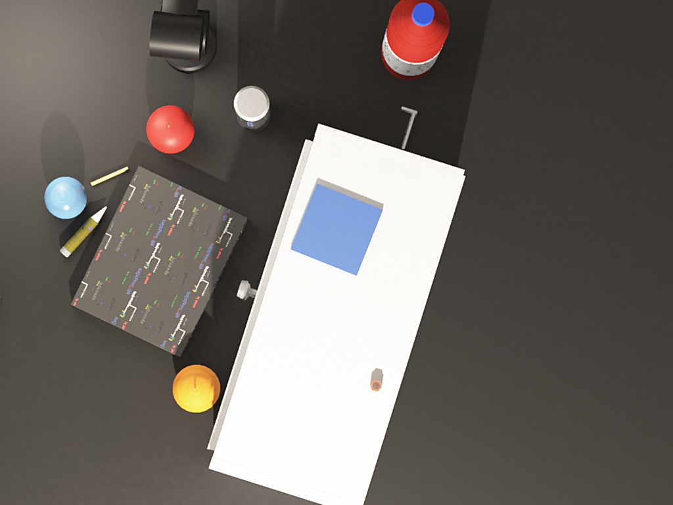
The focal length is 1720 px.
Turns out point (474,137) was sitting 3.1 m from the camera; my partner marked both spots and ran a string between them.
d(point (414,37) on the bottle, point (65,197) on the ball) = 0.7 m.
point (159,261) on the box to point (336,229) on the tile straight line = 0.4 m.
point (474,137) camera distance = 3.1 m.
